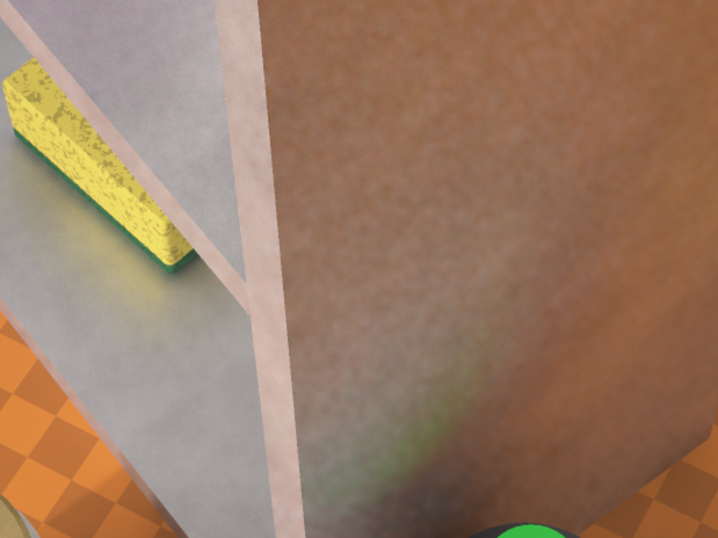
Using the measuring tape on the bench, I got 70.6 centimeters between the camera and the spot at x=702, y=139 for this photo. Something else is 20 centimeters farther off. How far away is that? It works out to 90.6 centimeters.
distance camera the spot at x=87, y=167 Depth: 94.3 centimeters.
